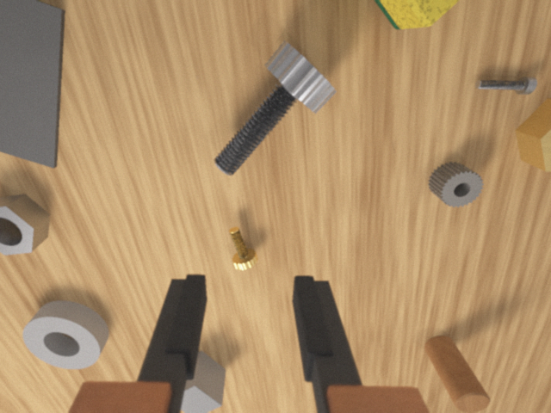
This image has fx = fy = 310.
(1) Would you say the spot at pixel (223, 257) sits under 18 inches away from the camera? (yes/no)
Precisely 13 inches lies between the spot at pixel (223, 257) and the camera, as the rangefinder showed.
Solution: yes
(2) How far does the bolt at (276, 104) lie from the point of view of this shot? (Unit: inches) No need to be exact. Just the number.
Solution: 9
